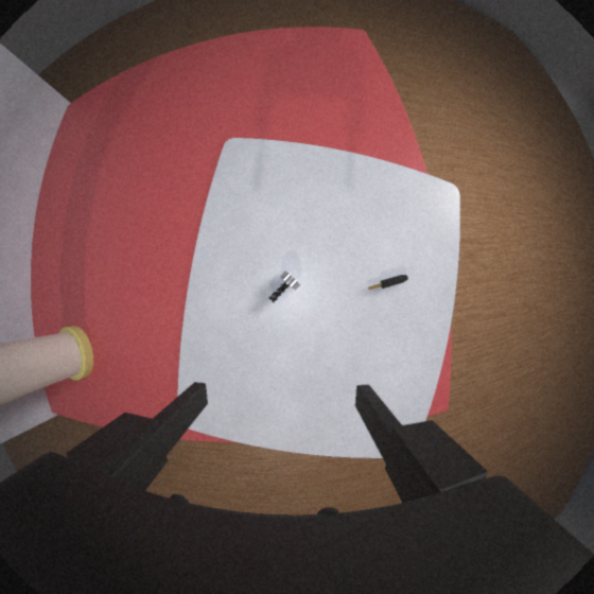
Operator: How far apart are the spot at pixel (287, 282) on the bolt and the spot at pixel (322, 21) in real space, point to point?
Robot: Approximately 250.3 centimetres.
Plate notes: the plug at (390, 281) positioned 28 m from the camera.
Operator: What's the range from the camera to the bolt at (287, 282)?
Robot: Approximately 26.5 centimetres.
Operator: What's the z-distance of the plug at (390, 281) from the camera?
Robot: About 27.8 centimetres, going by the photo. Is 28 m a typo?
